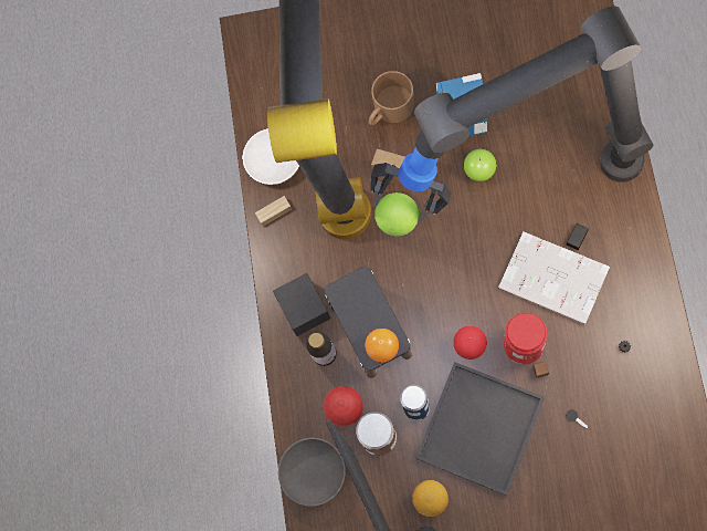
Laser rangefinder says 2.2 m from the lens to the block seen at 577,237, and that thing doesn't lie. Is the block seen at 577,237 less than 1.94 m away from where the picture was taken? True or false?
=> false
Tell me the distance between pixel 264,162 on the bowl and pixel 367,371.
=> 0.47 m
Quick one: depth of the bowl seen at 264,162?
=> 2.32 m
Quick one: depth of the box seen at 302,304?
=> 2.18 m
